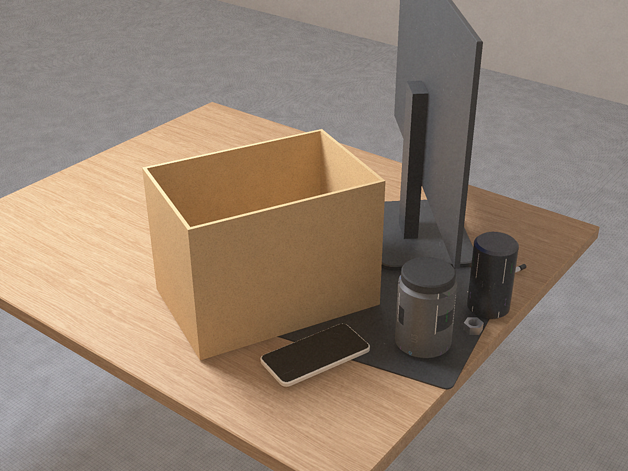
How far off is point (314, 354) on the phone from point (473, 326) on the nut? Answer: approx 24.4 cm
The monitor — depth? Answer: It's about 134.5 cm away.
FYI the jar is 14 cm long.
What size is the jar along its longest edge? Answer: 14 cm, going by the figure you gave.
